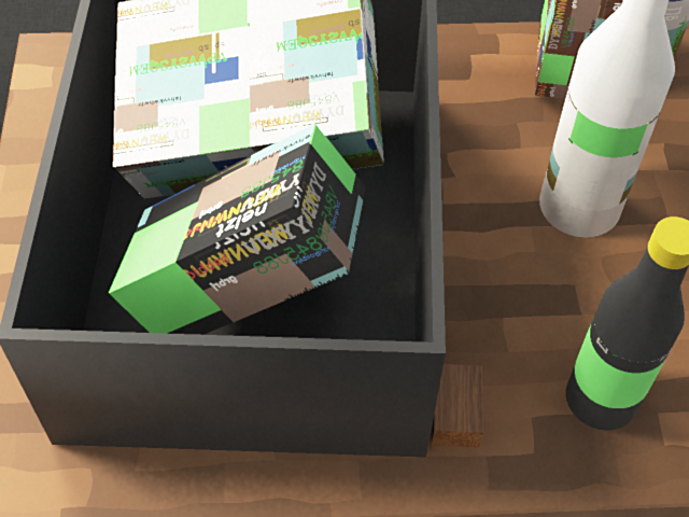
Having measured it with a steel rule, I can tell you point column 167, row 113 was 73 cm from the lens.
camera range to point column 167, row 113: 73 cm
